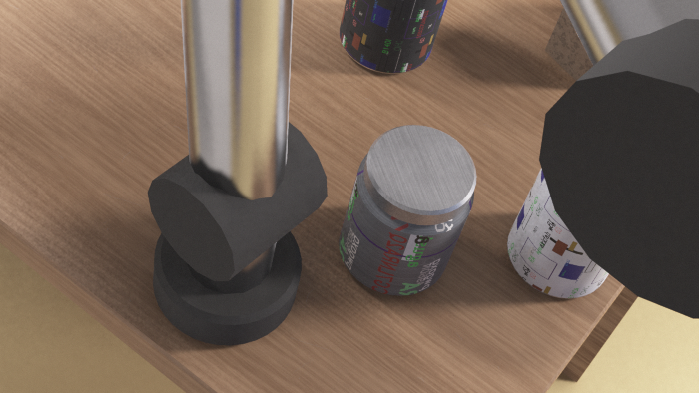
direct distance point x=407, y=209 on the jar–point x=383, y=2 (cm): 19.8
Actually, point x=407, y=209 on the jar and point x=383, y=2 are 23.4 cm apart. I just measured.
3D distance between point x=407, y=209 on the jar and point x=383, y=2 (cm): 23.4
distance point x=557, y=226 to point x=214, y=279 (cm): 26.7
